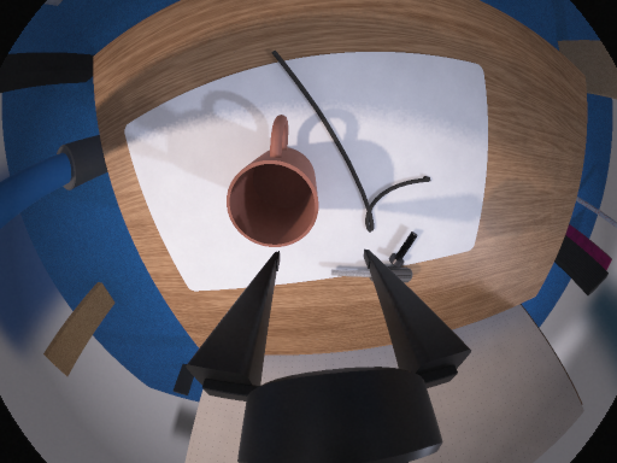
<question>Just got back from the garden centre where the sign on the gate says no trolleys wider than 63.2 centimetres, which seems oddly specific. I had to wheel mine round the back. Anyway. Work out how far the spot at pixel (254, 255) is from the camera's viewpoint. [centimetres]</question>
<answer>30.9</answer>
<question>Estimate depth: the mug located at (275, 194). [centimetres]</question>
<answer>26.1</answer>
